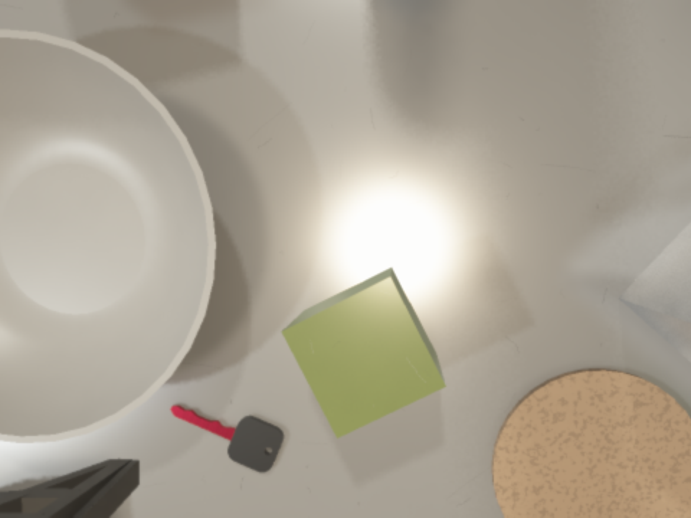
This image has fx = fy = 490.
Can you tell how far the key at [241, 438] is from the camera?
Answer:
About 244 millimetres from the camera.
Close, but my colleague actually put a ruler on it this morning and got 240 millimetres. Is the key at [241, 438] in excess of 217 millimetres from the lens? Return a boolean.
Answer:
true
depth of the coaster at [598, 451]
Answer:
That's 221 millimetres.
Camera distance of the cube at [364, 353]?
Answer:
The camera is 186 millimetres from the cube at [364, 353].
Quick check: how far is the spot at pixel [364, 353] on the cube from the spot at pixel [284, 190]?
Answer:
It comes to 89 millimetres.
